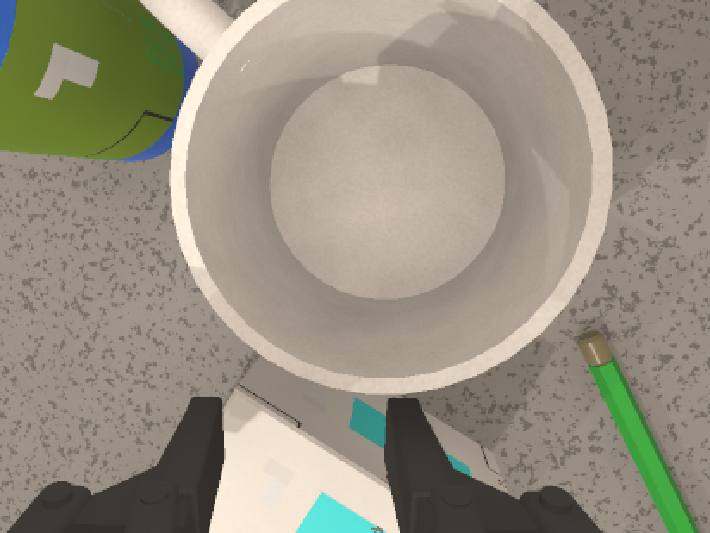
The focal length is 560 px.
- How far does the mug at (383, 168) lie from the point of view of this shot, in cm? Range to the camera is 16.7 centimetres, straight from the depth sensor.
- It's 16.7 centimetres.
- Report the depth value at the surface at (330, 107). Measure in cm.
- 16.5 centimetres.
